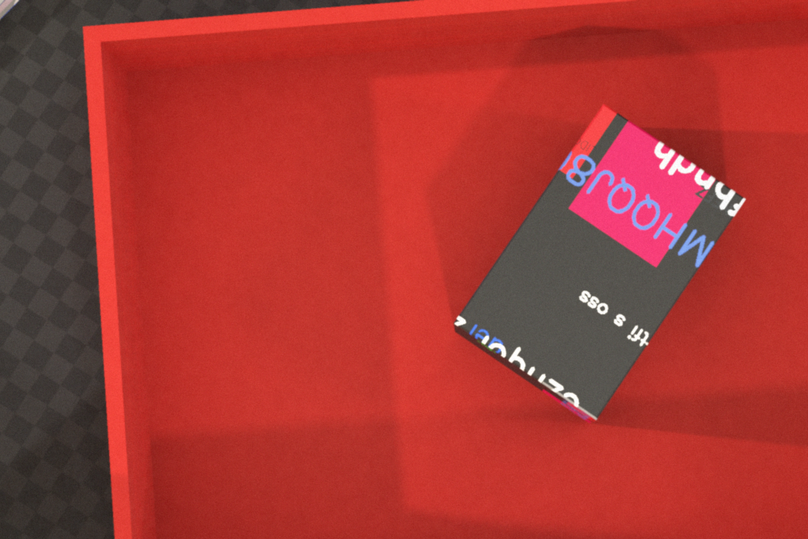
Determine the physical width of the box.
approx. 0.075 m
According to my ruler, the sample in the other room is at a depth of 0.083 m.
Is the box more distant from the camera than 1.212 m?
no
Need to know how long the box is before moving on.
approx. 0.121 m
